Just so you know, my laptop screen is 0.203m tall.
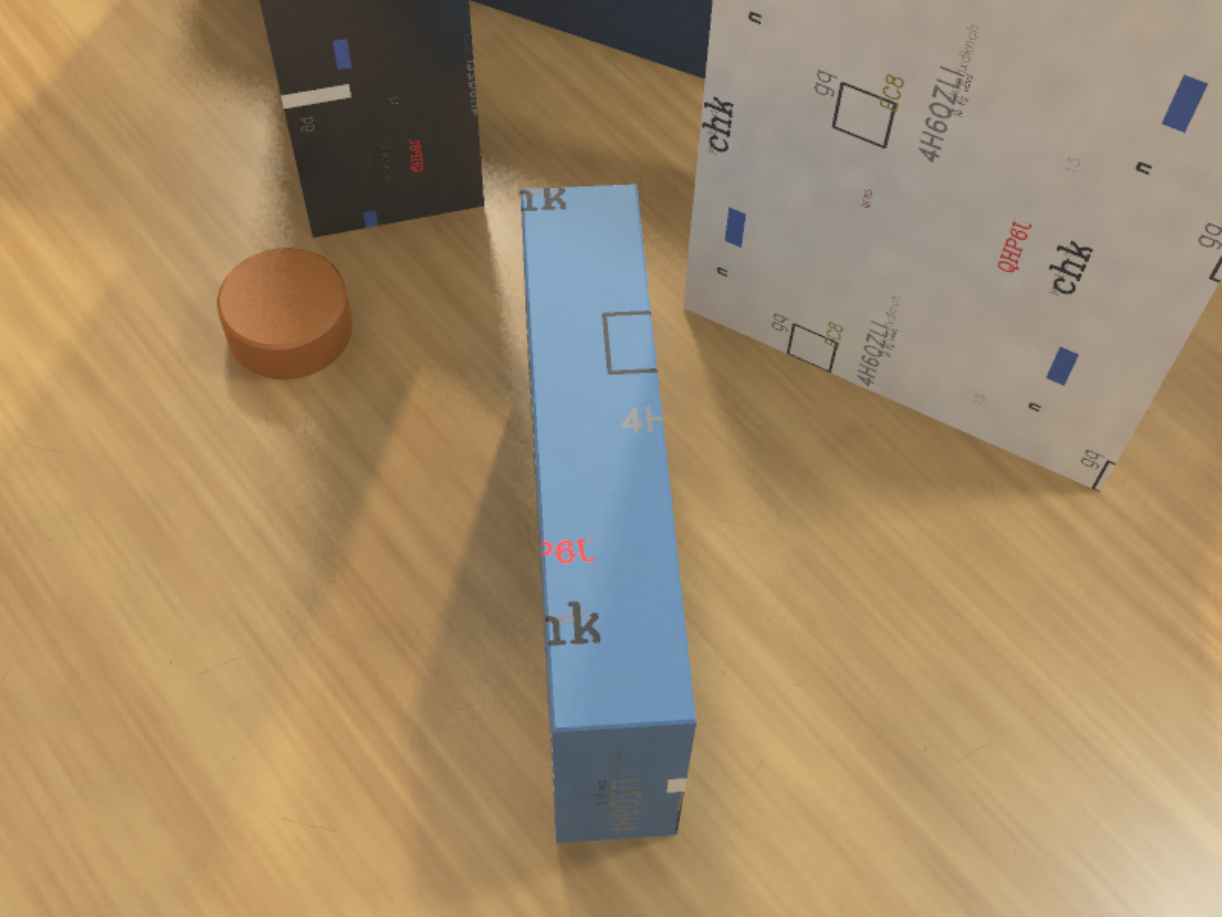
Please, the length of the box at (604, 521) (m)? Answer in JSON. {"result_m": 0.192}
